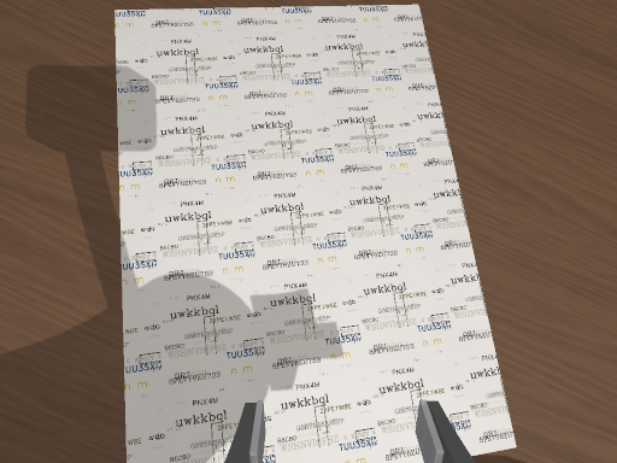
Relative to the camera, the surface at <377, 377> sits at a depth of 22.5 centimetres.
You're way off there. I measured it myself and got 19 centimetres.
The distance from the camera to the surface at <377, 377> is 19 centimetres.
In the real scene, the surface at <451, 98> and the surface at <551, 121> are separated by 6.2 centimetres, point to point.
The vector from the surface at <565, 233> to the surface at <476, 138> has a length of 7.2 centimetres.
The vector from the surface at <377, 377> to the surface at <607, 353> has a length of 12.4 centimetres.
